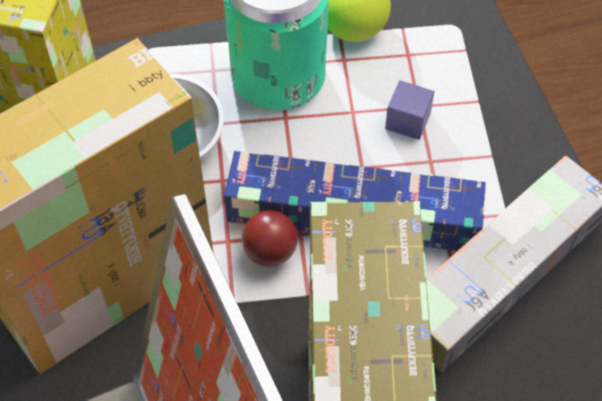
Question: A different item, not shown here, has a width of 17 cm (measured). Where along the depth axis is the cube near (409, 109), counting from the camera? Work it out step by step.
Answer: True span ~ 3.4 cm
Edges: (389, 103), (429, 116)
Span in the image = sqrt((429 - 389)**2 + (116 - 103)**2) = 42 px
Focal length ~ 1060 px
Distance from the camera = focal length * true span / span in the image = 1060 * 3.4 / 42 = 85.8 cm
